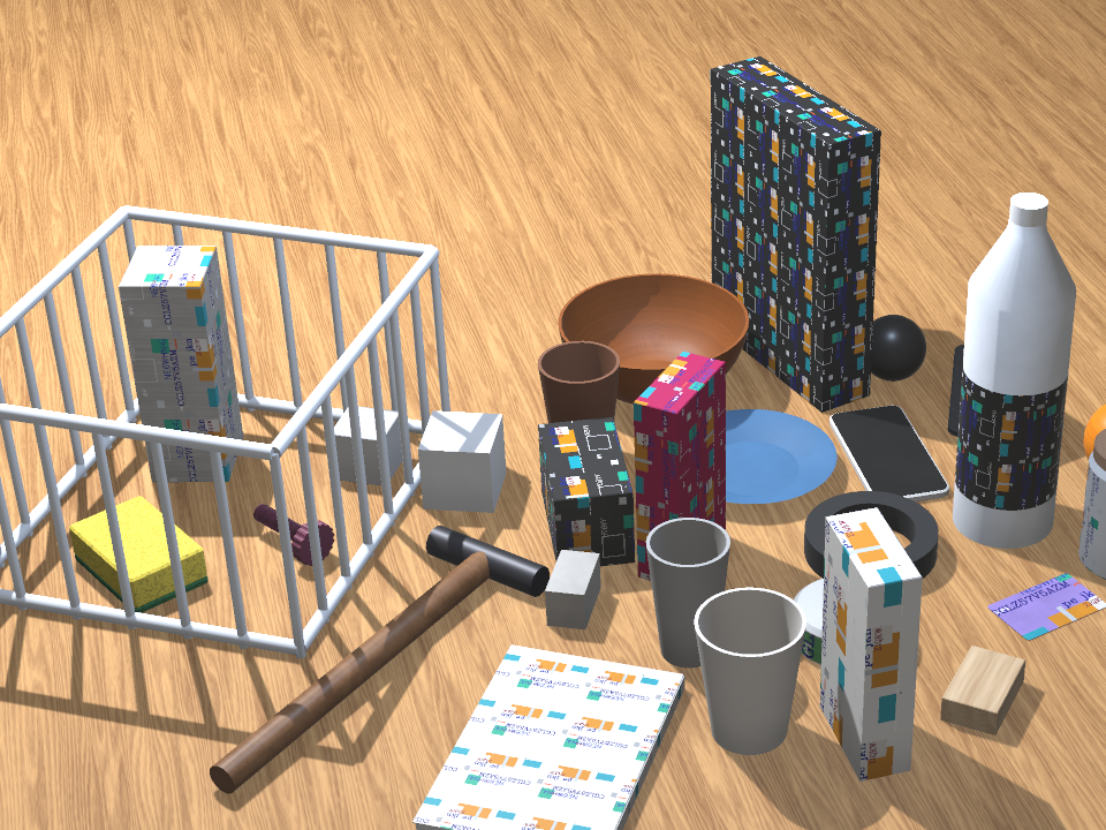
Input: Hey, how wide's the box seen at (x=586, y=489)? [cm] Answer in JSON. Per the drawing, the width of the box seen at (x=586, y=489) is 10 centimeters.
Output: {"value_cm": 10}
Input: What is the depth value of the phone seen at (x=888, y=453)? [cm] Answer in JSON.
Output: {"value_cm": 268}
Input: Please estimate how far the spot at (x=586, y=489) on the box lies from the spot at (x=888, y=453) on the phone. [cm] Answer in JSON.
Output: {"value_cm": 42}
